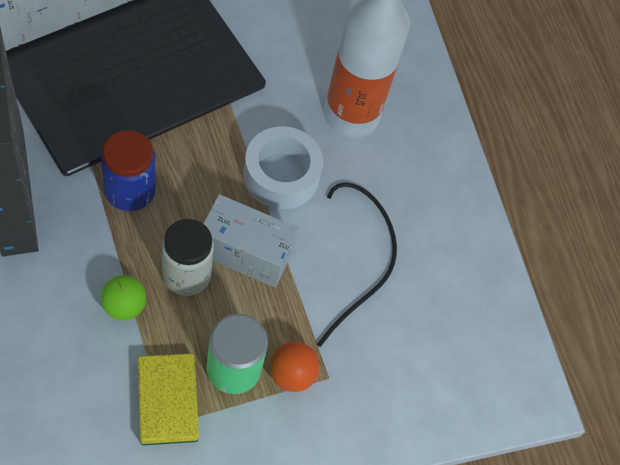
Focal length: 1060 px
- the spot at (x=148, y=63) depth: 1.6 m
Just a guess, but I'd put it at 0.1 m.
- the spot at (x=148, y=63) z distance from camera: 1.6 m
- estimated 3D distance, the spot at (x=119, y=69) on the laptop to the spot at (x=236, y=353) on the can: 0.5 m
